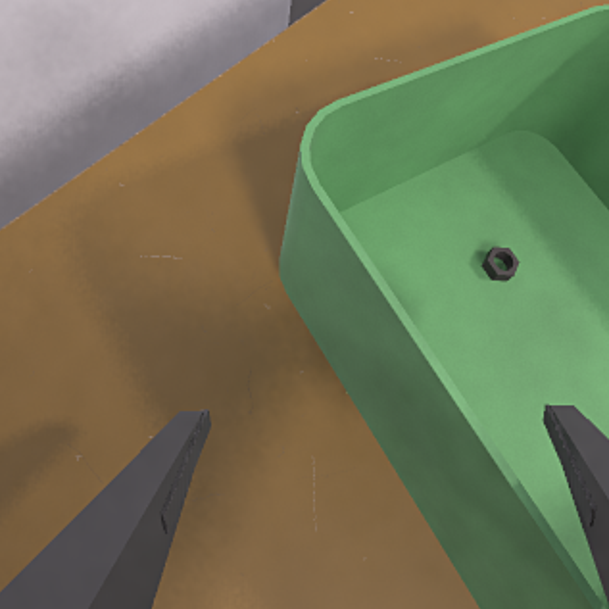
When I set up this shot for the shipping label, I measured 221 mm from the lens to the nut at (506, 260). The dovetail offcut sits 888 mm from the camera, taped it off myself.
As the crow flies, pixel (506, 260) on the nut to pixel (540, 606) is 132 mm.
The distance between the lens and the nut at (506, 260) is 221 mm.
